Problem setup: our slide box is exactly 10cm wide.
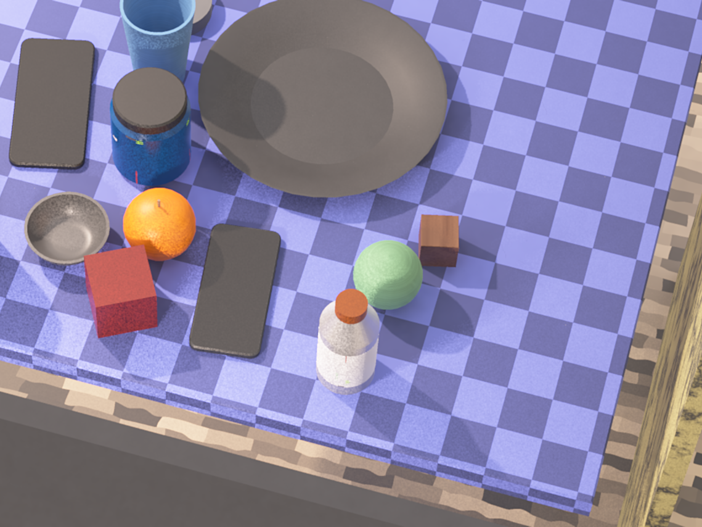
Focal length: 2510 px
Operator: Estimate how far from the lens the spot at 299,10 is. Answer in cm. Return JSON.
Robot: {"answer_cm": 259}
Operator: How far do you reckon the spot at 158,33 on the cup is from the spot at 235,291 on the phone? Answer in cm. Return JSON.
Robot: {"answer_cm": 26}
